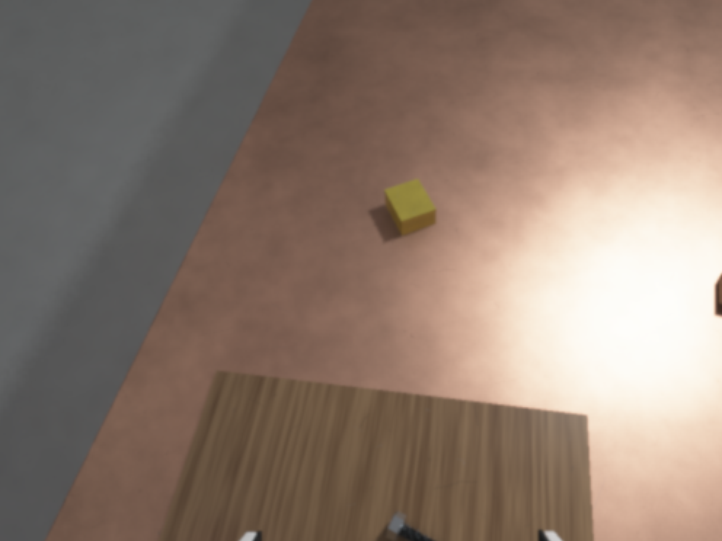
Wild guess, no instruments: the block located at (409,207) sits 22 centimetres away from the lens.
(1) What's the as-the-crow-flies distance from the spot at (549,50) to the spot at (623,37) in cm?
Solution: The distance from the spot at (549,50) to the spot at (623,37) is 7.4 centimeters.
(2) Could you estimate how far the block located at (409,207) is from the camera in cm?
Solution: The block located at (409,207) is at a depth of 39 centimeters.
